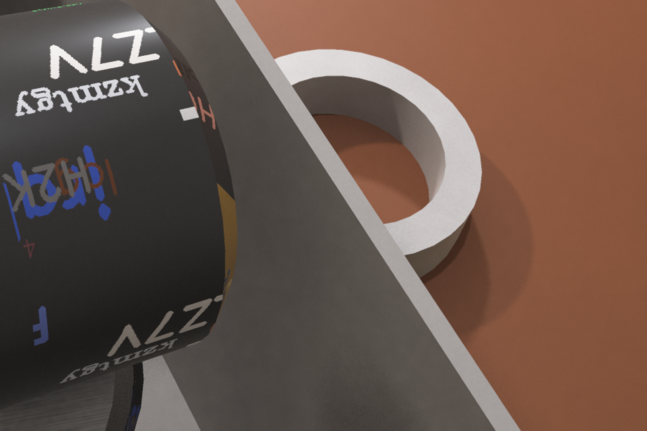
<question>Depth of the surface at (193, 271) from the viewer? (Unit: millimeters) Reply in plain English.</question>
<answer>It's about 211 mm away.</answer>
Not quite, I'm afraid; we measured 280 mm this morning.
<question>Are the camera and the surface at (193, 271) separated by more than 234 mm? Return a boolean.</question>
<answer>true</answer>
